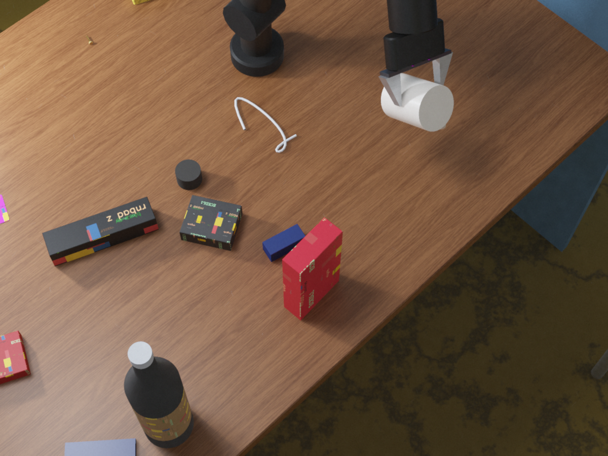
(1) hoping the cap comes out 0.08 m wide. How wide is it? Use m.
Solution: 0.04 m.
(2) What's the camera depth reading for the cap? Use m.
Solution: 1.66 m.
